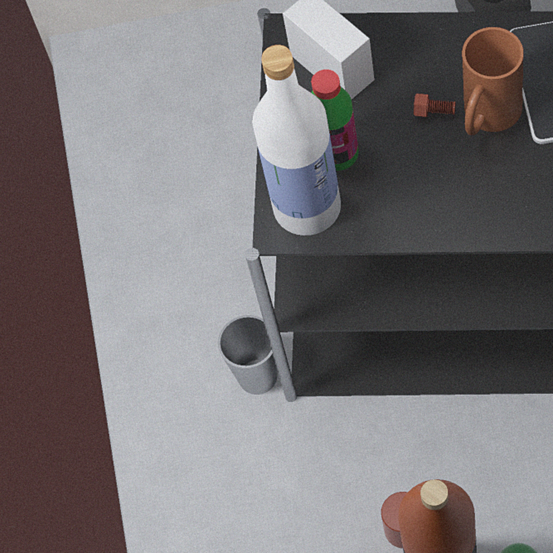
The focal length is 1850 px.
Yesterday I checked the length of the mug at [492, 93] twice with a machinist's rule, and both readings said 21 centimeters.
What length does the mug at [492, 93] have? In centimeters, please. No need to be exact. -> 21 centimeters
